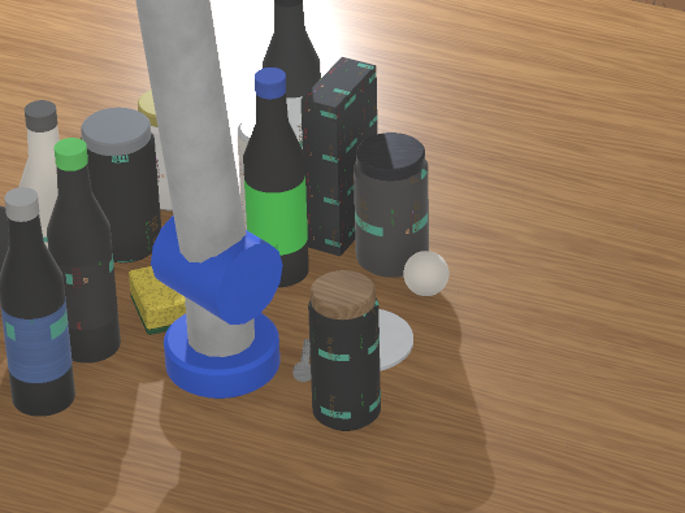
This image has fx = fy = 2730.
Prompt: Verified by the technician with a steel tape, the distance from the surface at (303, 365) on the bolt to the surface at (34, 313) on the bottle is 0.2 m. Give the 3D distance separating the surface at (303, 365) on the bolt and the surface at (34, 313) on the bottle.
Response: 0.2 m.

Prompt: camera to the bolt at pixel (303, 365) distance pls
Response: ~1.94 m.

